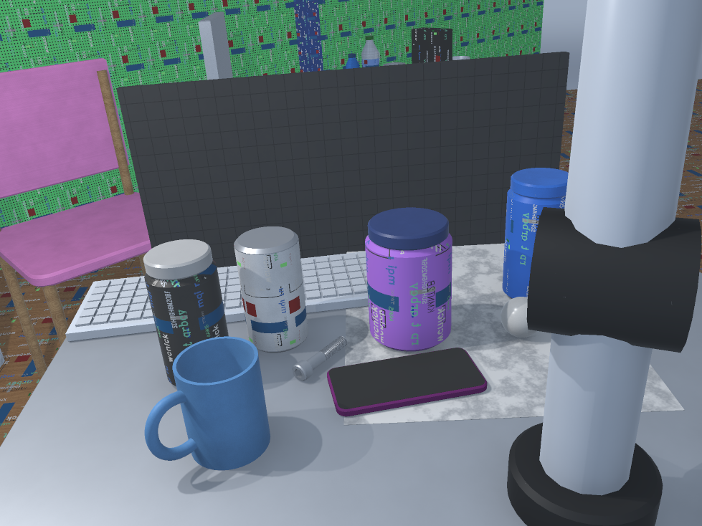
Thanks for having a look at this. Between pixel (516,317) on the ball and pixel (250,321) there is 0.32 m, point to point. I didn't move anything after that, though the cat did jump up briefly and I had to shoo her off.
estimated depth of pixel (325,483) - 0.563 m
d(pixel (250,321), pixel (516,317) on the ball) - 0.32 m
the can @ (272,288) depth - 0.719 m
